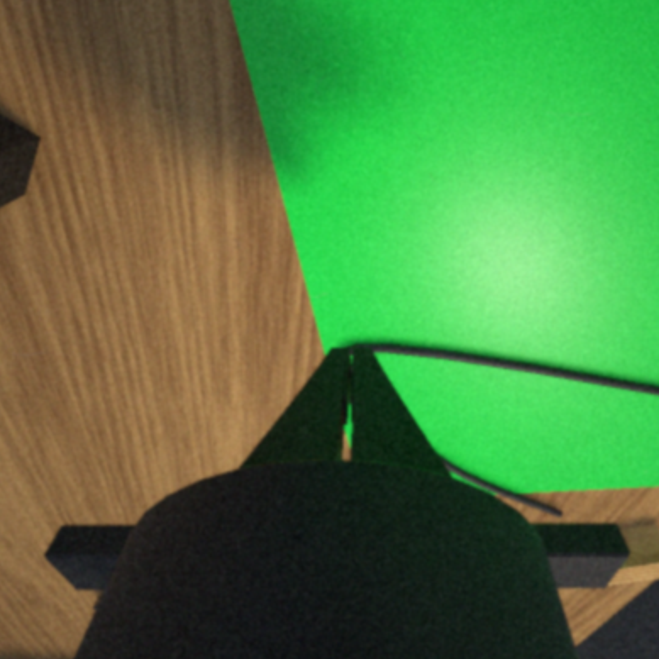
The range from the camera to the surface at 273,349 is 0.218 meters.
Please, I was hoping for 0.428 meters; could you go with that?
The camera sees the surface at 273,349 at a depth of 0.218 meters.
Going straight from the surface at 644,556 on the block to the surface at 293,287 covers 0.3 meters.
